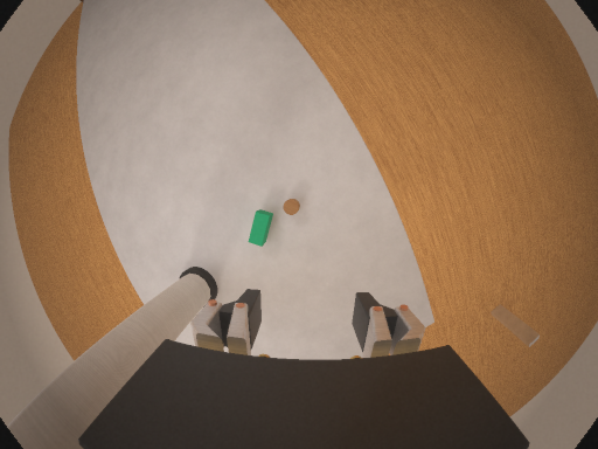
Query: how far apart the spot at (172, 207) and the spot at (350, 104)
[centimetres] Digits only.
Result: 95.2
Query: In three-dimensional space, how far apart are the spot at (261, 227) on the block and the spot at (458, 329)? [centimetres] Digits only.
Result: 155.9
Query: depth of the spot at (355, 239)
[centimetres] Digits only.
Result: 39.2
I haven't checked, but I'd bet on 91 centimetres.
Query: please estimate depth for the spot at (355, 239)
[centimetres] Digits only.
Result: 39.2
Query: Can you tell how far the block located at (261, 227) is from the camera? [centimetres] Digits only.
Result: 36.7
